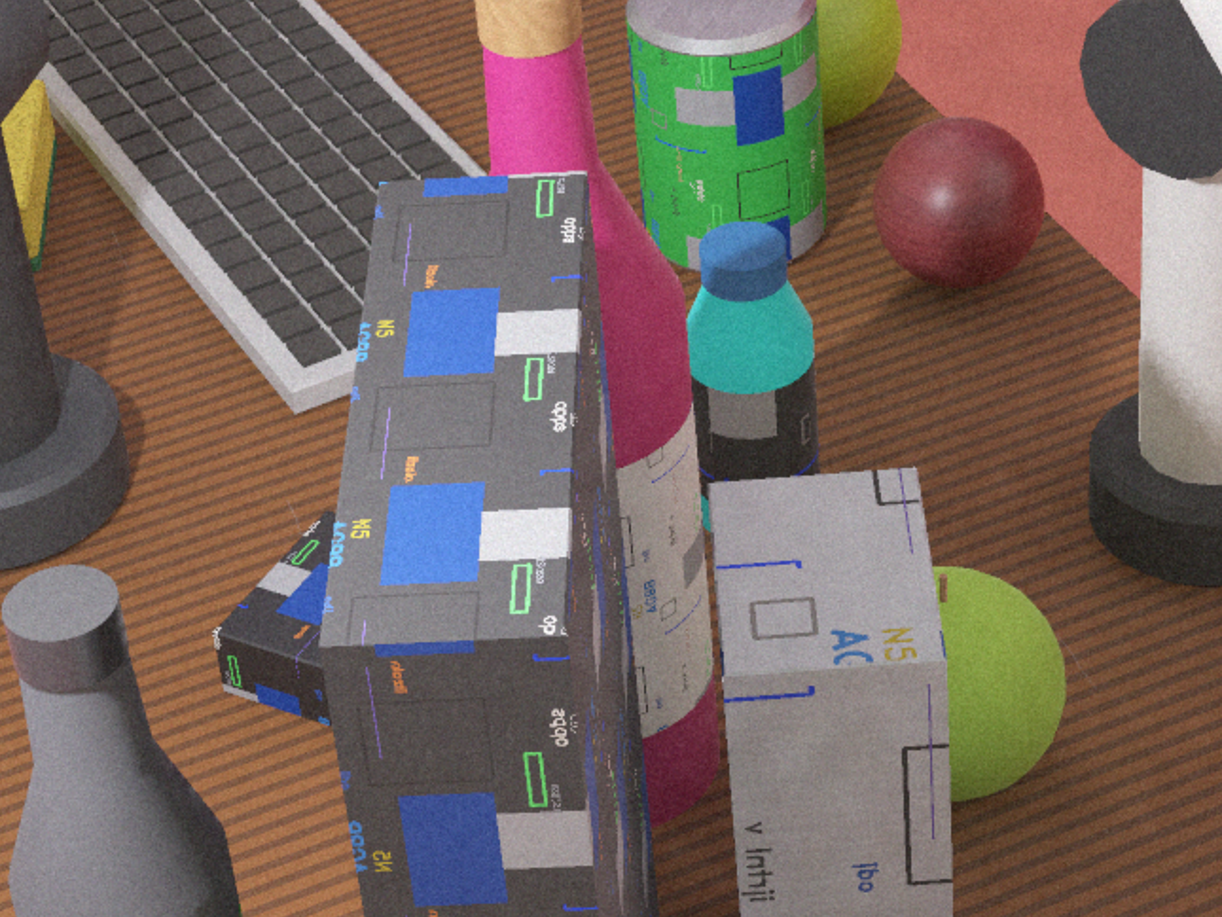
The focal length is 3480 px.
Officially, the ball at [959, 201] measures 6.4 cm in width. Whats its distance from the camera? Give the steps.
True size ≈ 6.4 cm (your figure)
Endpoints: (874, 201), (1042, 201)
Apparent size = 1042 - 874 = 168 px
Depth = focal length · true size / apparent size = 3480 · 6.4 / 168 = 132.6 cm
